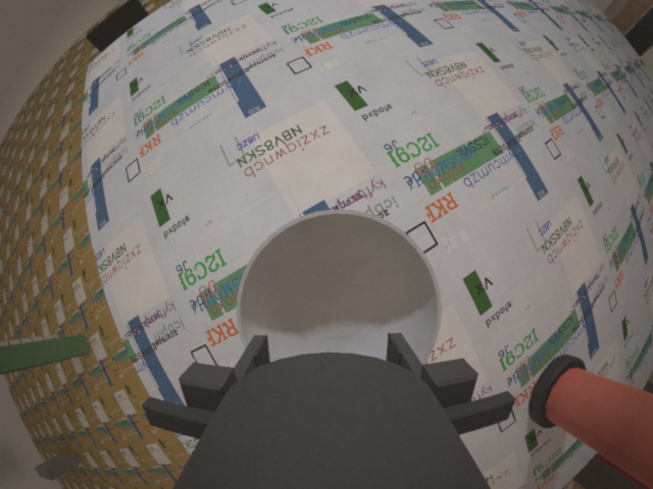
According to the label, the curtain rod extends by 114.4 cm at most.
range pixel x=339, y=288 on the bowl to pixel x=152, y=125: 29 cm
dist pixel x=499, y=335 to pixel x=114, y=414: 193.3 cm
